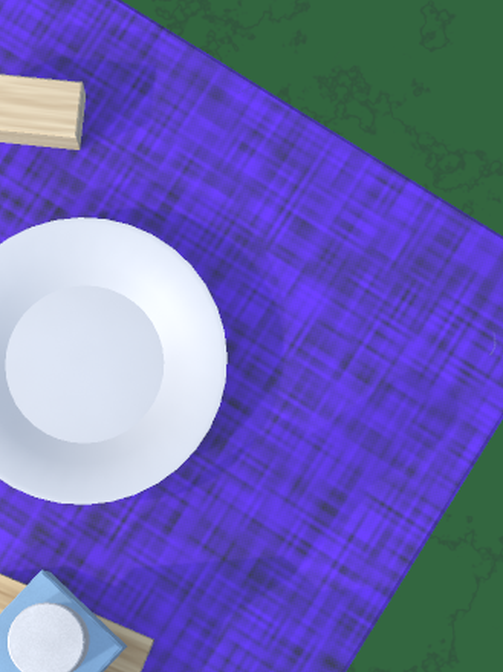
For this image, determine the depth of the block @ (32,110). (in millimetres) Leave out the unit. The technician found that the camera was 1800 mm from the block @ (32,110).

1800

